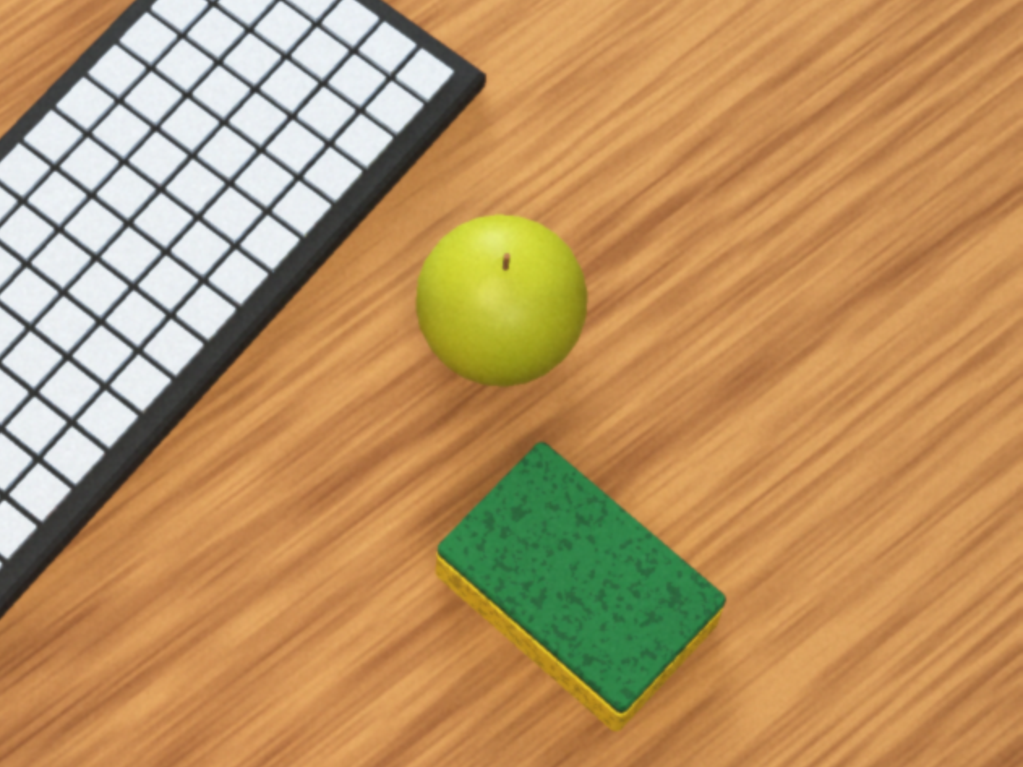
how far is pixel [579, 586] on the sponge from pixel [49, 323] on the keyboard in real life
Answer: Roughly 8.9 inches.
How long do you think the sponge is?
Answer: Roughly 3.6 inches.
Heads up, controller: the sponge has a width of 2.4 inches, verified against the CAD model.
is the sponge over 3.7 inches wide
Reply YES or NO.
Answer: NO.
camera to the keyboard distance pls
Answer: Roughly 45.3 inches.
